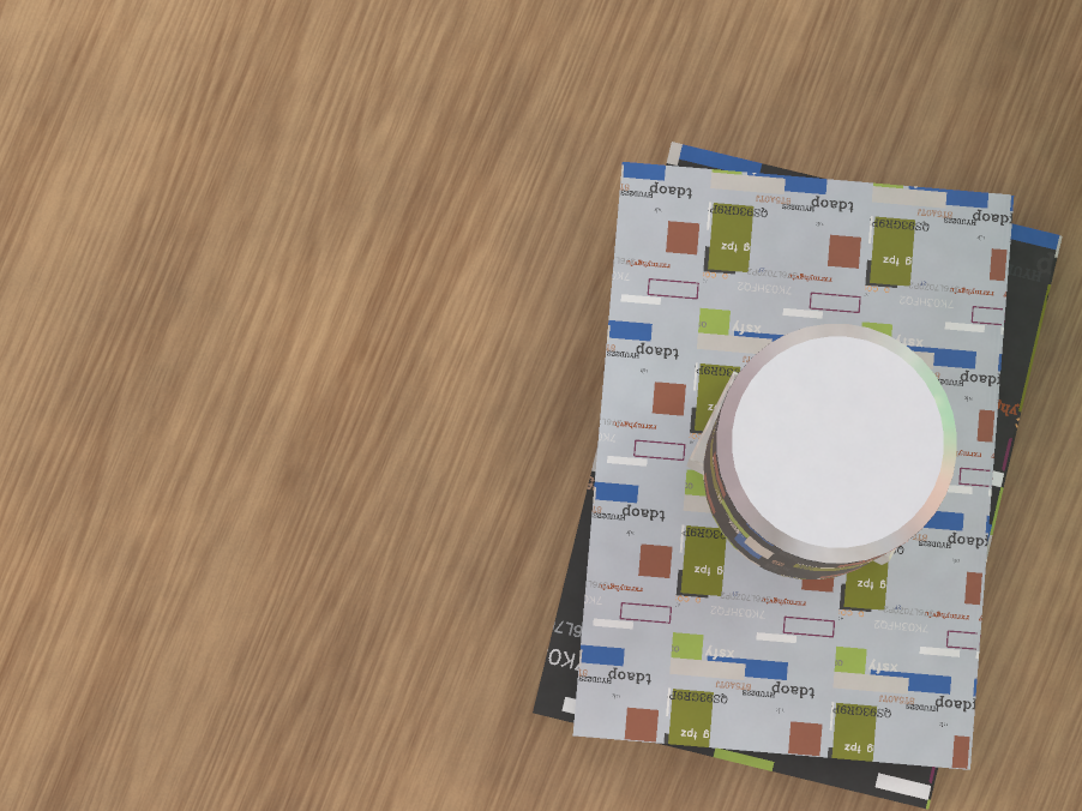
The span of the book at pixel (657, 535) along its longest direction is 7.2 inches.
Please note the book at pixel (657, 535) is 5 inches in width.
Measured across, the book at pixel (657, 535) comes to 5 inches.
